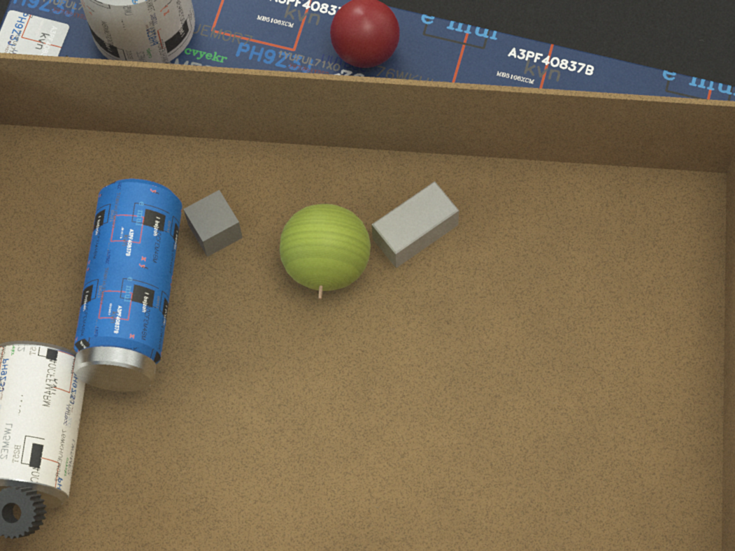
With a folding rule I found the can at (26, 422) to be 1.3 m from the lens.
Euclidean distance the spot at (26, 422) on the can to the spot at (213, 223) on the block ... 0.21 m
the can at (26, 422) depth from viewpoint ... 1.3 m
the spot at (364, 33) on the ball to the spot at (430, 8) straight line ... 1.05 m
